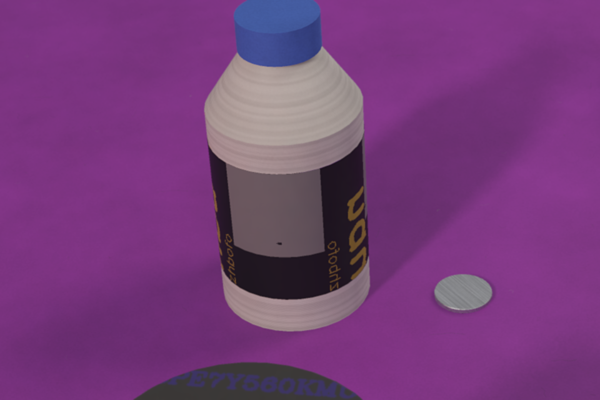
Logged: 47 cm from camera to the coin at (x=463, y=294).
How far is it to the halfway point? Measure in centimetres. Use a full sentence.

That would be 23.5 cm.

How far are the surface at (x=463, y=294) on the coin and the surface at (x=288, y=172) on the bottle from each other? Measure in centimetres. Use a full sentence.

Measured in 3D, the distance from the surface at (x=463, y=294) on the coin to the surface at (x=288, y=172) on the bottle is 7.7 cm.

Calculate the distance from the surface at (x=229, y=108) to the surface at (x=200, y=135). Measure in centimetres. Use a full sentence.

A straight line from the surface at (x=229, y=108) to the surface at (x=200, y=135) would be 13 cm long.

